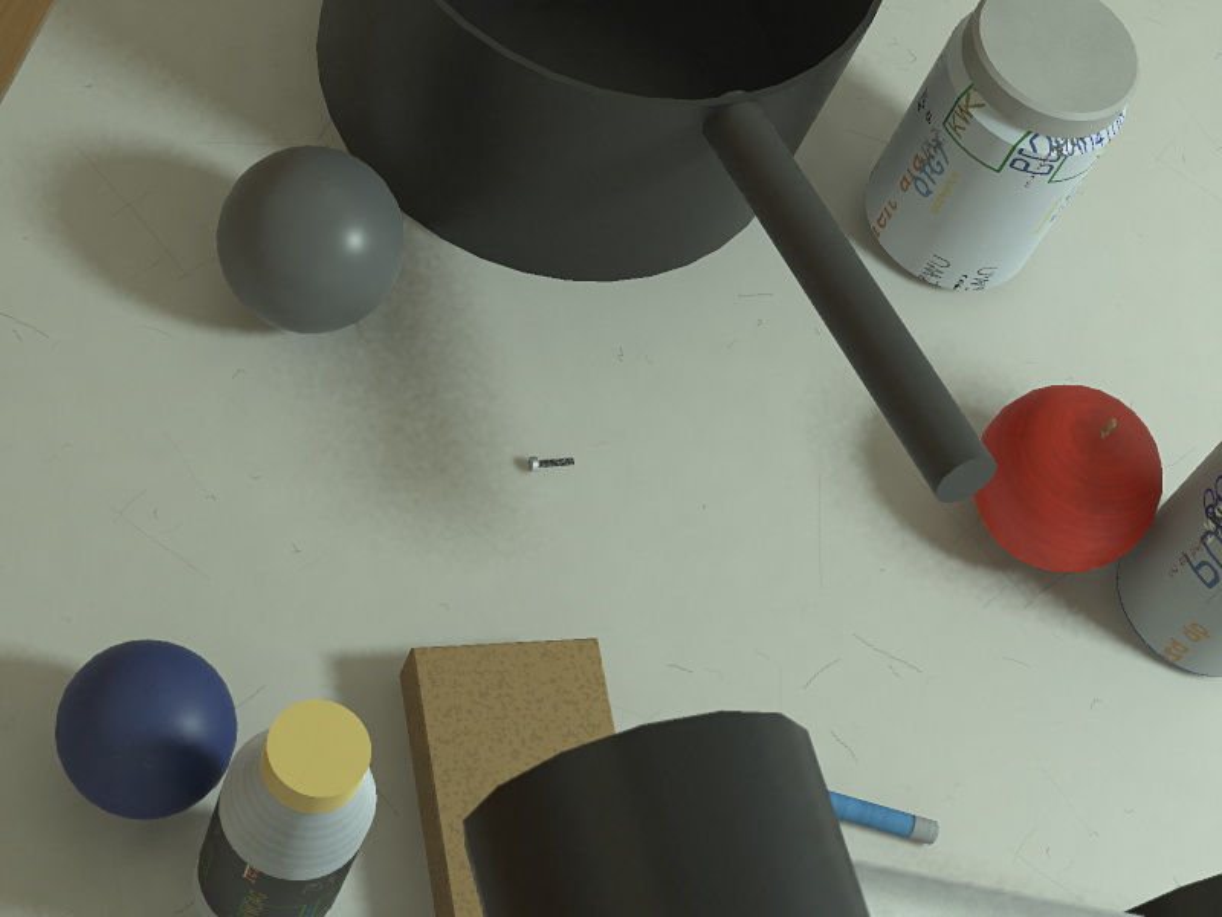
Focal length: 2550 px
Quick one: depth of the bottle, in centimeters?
around 73.2 cm
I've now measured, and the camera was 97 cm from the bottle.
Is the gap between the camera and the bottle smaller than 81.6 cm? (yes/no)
no
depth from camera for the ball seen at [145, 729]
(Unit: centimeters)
around 103.2 cm
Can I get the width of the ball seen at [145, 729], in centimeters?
around 7.4 cm
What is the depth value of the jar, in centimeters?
around 123.3 cm
